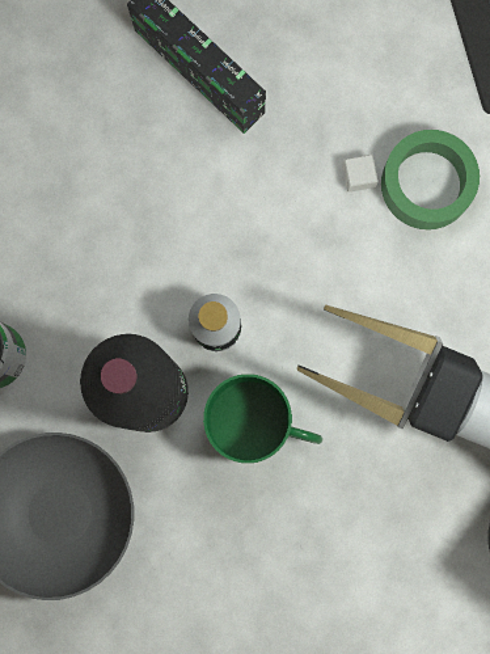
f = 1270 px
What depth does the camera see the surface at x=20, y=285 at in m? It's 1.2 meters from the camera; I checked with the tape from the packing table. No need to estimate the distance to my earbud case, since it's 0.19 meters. 1.2 meters.
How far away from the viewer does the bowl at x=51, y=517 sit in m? 1.18 meters.
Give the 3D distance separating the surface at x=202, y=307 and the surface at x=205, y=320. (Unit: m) 0.01 meters.
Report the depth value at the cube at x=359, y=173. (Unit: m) 1.18 meters.
